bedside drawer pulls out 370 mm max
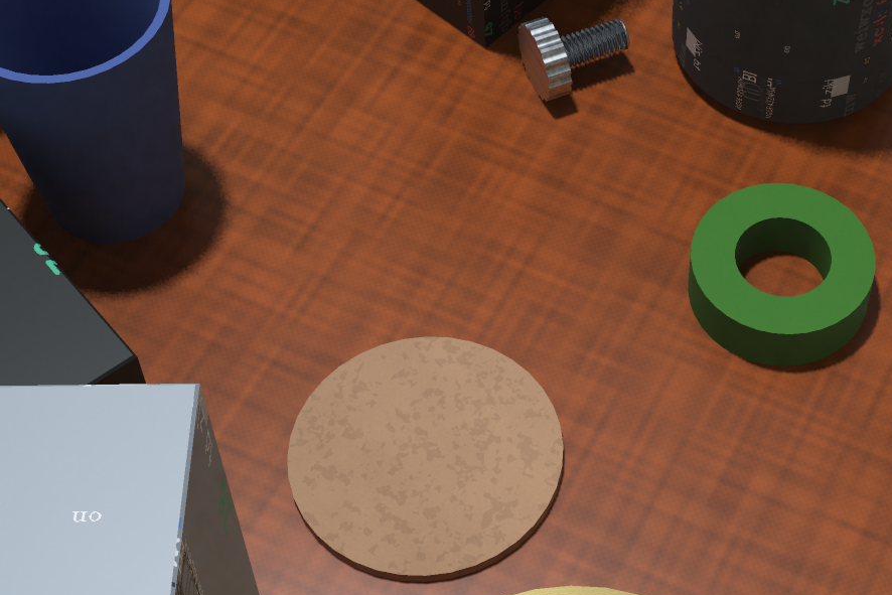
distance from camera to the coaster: 621 mm
